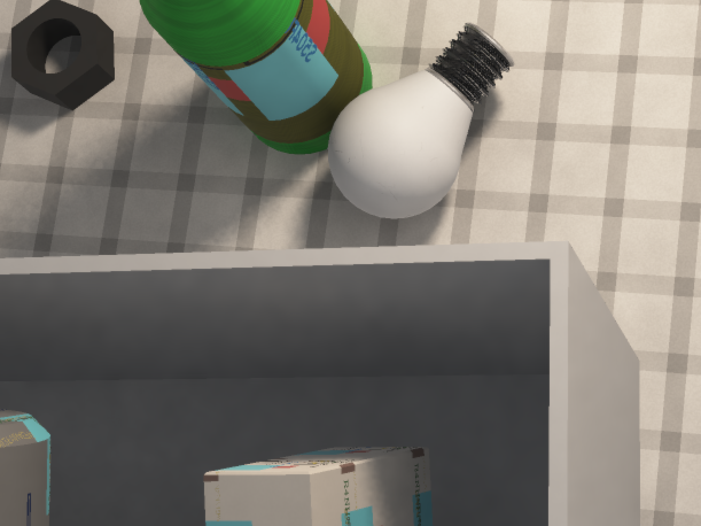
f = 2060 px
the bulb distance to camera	776mm
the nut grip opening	43mm
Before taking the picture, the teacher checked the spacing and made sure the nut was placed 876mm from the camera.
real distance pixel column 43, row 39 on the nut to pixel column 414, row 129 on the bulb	187mm
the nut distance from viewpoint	876mm
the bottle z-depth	716mm
